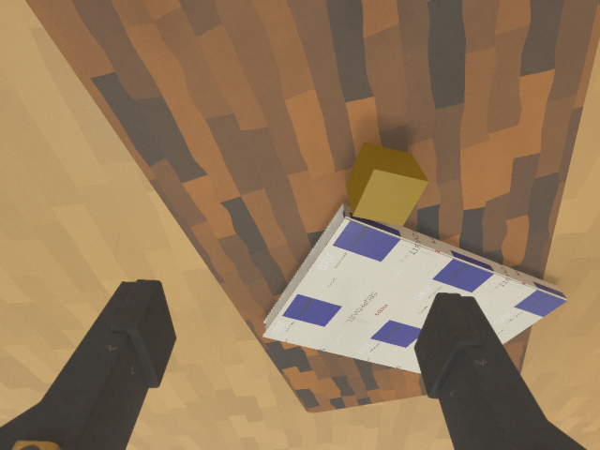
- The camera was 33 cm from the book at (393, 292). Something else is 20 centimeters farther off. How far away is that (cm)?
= 53
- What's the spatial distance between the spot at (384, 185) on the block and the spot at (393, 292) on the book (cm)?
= 14.1
